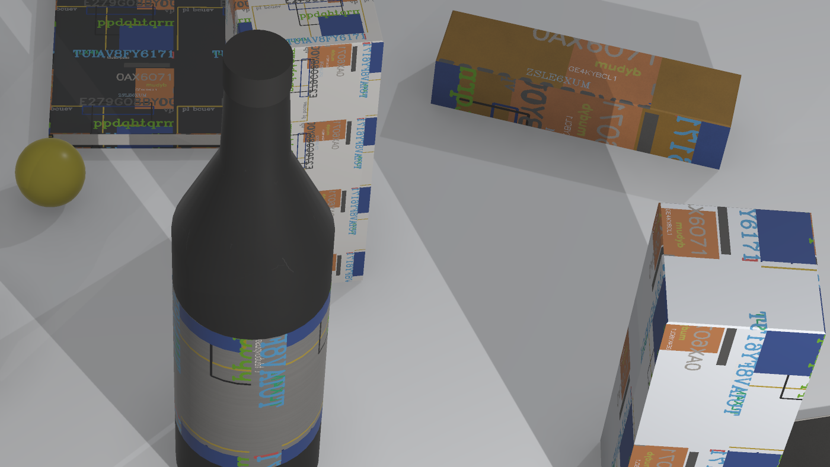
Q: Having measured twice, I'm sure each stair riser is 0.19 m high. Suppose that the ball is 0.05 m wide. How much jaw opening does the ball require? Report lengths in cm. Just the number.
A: 5
